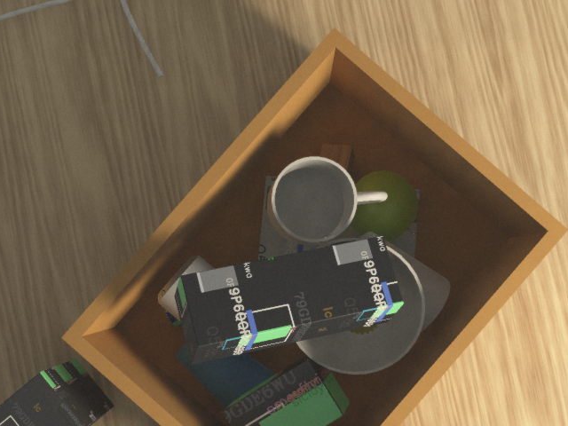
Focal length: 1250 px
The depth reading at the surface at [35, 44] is 1.44 m.
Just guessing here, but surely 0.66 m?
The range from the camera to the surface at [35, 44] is 1.44 m.
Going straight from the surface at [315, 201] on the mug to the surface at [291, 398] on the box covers 0.22 m.
